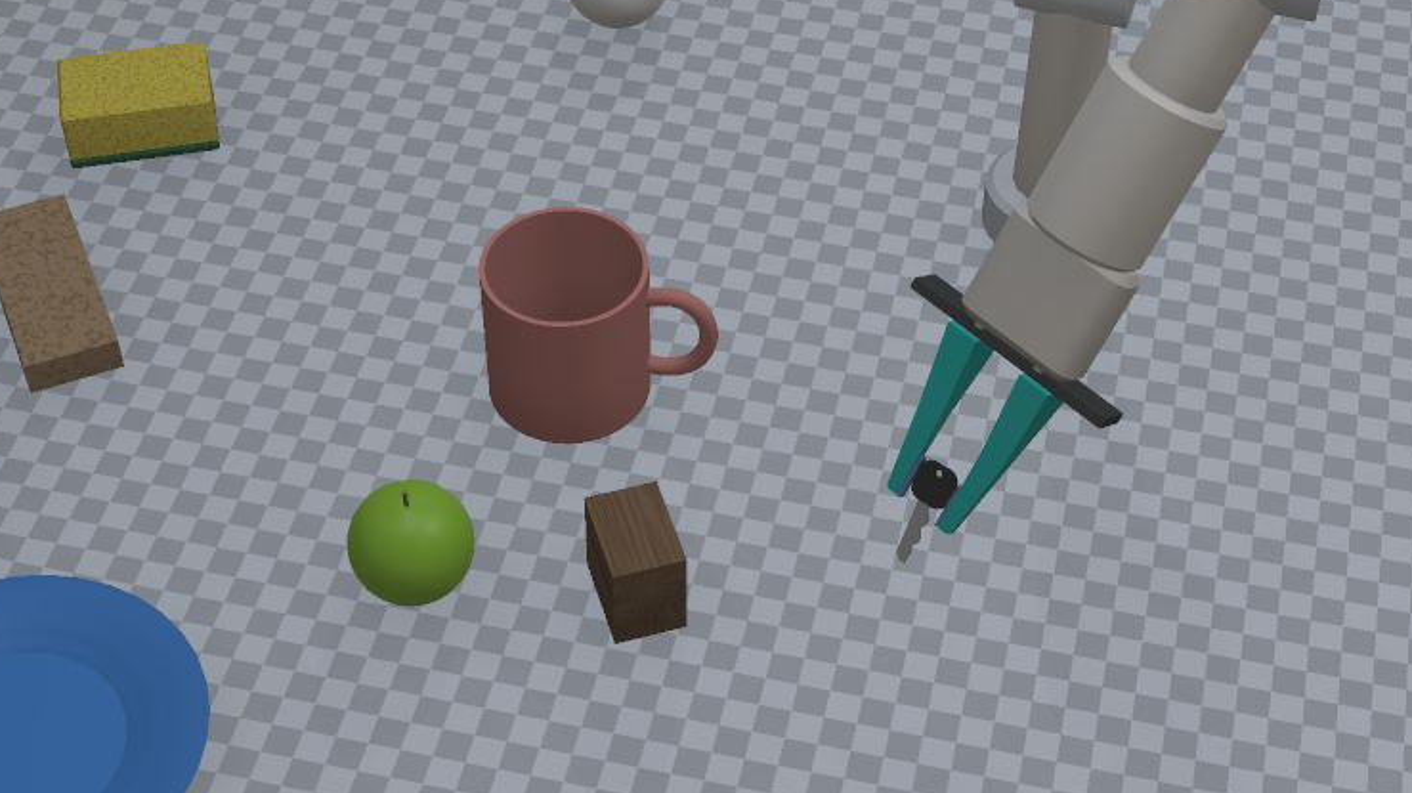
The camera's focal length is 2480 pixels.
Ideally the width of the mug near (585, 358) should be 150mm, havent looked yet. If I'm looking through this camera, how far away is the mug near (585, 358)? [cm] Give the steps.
True size ≈ 11.8 cm
Endpoints: (487, 244), (645, 403)
Size in pixels = √((645 − 487)² + (403 − 244)²) = 224 px
Depth = focal length × true size ÷ size in pixels = 2480 × 11.8 ÷ 224 = 130.6 cm
